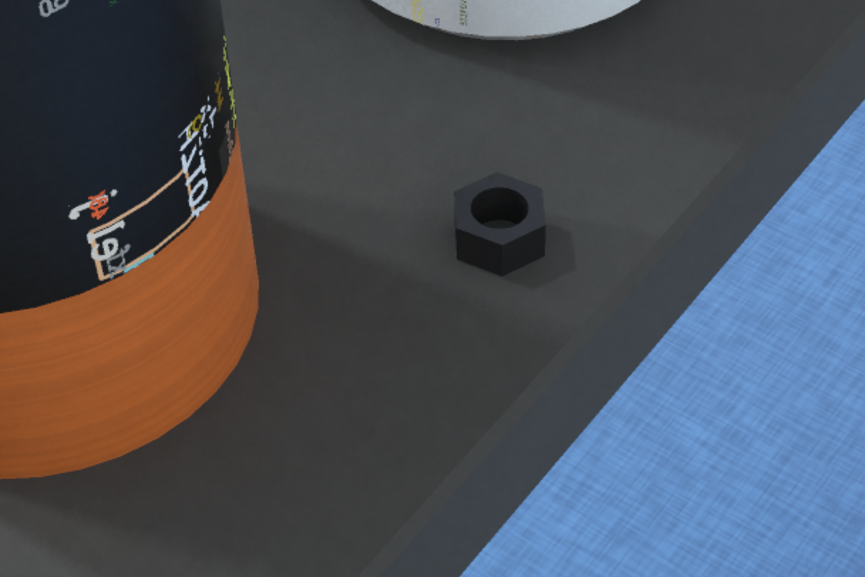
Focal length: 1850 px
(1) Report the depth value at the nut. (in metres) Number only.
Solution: 0.341
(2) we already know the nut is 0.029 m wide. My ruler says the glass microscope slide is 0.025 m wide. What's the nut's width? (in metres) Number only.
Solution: 0.029
